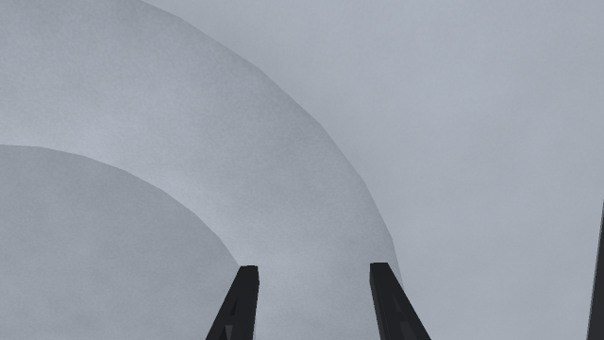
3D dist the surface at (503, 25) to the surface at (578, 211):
73 millimetres
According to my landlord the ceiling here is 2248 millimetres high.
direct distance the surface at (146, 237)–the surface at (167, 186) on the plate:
23 millimetres
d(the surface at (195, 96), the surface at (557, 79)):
105 millimetres
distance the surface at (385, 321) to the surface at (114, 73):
92 millimetres
